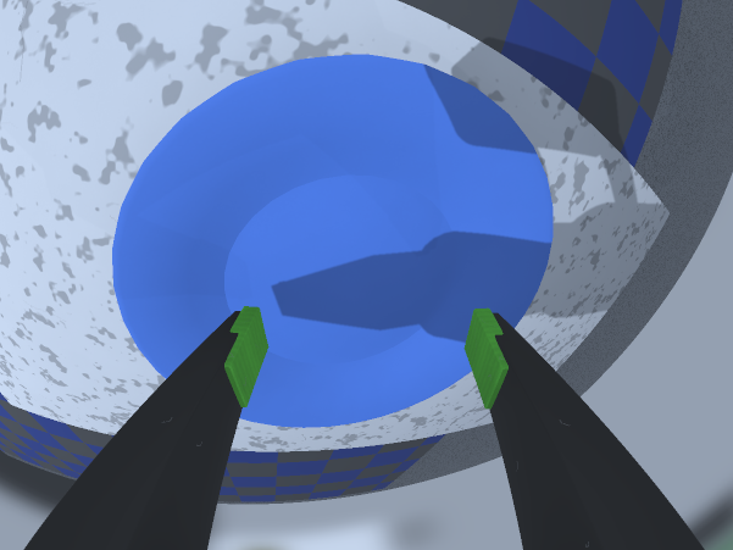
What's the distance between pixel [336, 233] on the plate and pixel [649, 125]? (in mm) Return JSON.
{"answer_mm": 203}
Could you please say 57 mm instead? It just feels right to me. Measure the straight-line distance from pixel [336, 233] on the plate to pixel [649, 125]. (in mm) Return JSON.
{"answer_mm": 203}
